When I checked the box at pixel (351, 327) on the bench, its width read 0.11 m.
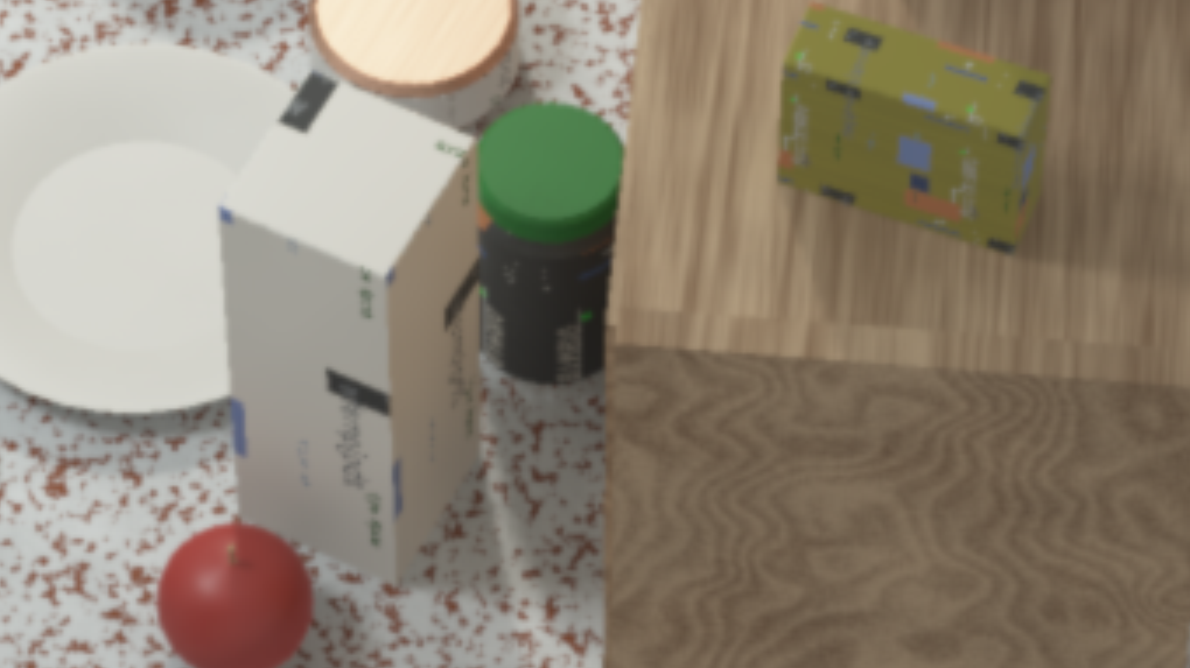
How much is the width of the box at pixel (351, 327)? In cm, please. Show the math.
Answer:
True size ≈ 11.0 cm (from the question)
Answer: 11.0 cm
